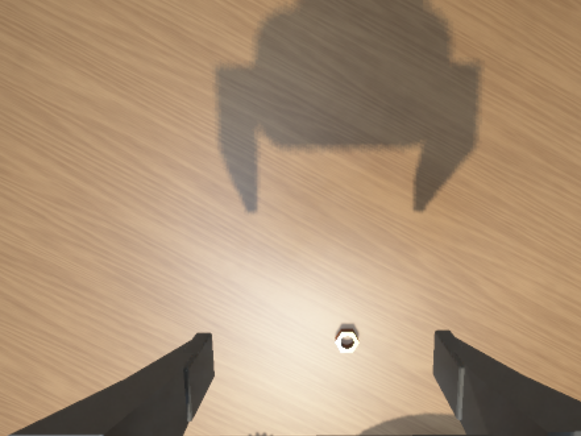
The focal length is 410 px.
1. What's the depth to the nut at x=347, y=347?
24.8 cm.
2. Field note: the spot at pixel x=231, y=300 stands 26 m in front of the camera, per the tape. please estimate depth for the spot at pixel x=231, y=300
I think there's been a mix-up: it looks like 25.5 cm, not 26 m.
